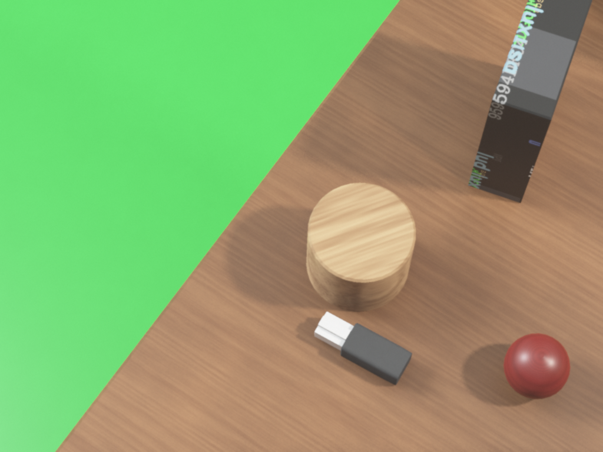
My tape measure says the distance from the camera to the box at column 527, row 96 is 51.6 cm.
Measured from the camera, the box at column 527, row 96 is 51.6 cm away.
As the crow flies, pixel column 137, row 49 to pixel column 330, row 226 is 93.3 cm.
